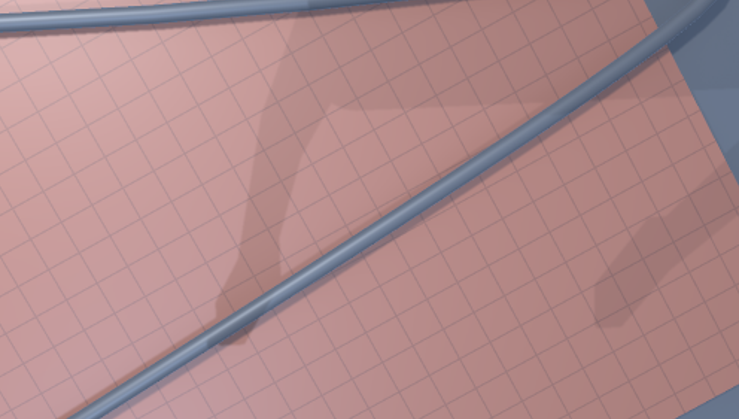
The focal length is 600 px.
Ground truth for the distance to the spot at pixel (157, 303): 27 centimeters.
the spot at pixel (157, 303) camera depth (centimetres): 27
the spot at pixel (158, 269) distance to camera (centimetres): 26.8
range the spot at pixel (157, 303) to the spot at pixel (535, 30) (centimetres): 21.1
